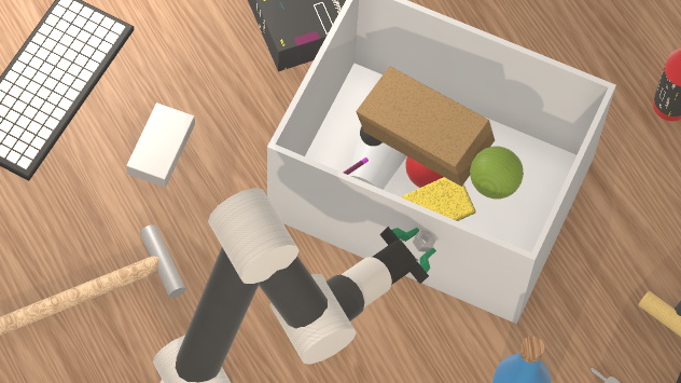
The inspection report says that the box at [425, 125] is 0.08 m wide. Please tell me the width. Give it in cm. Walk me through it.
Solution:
True size = 8.0 cm (given)
No estimate is needed, so the answer is 8.0 cm.
